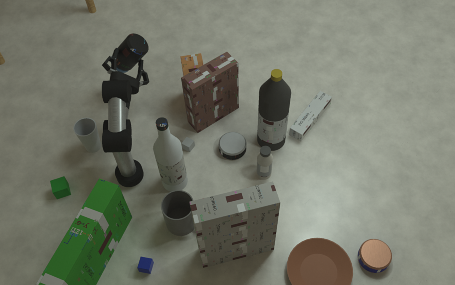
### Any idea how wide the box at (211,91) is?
~0.6 ft

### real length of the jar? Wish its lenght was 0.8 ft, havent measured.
~0.4 ft

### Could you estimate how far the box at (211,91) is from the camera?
~4.9 ft

